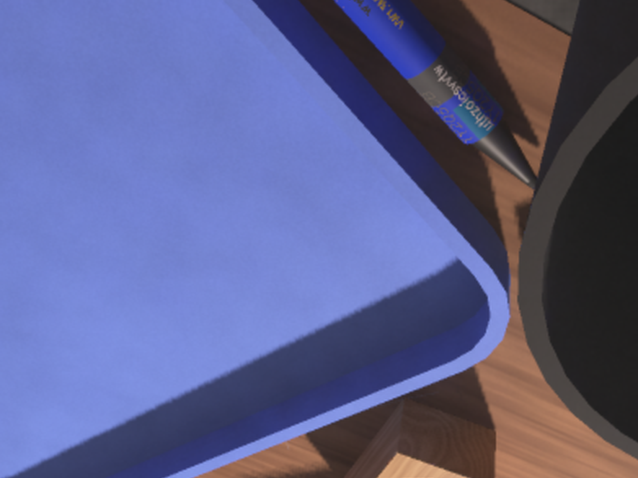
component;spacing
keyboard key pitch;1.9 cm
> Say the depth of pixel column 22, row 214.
Pixel column 22, row 214 sits about 23.1 cm away.
